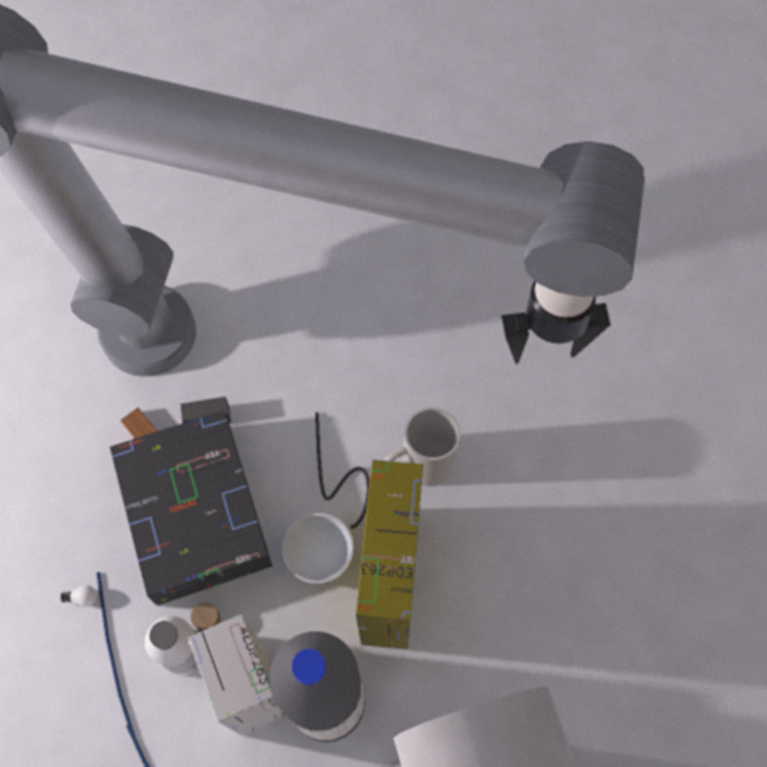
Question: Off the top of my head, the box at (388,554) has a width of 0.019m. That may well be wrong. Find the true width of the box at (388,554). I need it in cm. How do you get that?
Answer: Distance ≈ 108.7 cm
Edge pixels: (363, 552), (415, 556)
Apparent size = √((415 - 363)² + (556 - 552)²) = 52 px
Focal length ≈ 1030 px
Physical size = distance · apparent size / focal length = 108.7 · 52 / 1030 = 5.5 cm
